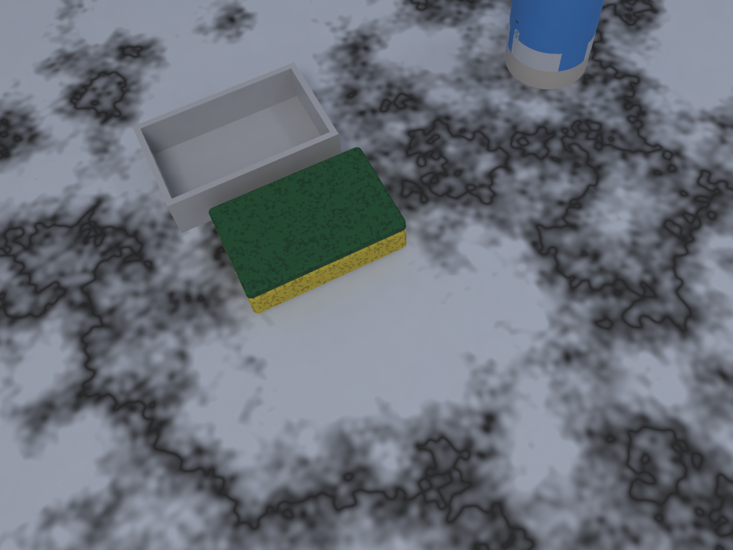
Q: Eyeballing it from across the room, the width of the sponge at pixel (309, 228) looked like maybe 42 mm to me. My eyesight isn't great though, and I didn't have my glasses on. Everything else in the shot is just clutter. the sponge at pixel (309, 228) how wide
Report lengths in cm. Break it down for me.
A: Depth ≈ 39.3 cm
Edges: (288, 176), (334, 278)
Span in pixels = √((334 − 288)² + (278 − 176)²) = 112 px
Focal length ≈ 750 px
Physical span = depth × span in pixels / focal length = 39.3 × 112 / 750 = 5.9 cm
